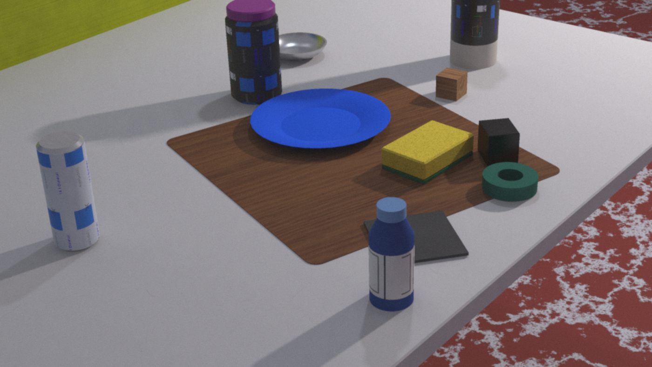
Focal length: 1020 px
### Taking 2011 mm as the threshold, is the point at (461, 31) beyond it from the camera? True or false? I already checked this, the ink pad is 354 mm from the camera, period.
False

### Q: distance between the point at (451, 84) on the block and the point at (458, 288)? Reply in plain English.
About 495 mm apart.

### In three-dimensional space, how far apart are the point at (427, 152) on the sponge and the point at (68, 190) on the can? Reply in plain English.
~453 mm

